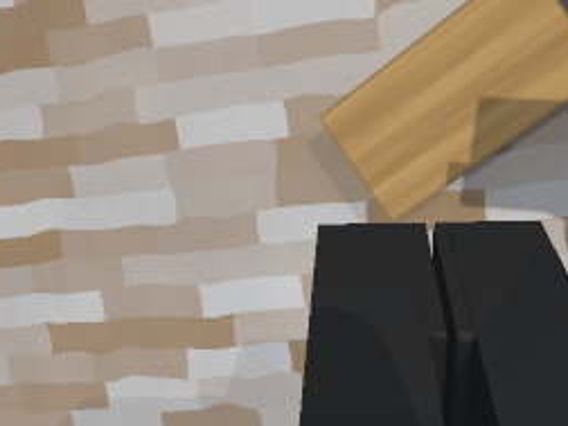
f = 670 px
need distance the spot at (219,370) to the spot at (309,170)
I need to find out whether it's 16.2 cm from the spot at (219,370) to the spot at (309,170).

Roughly 7.5 cm.

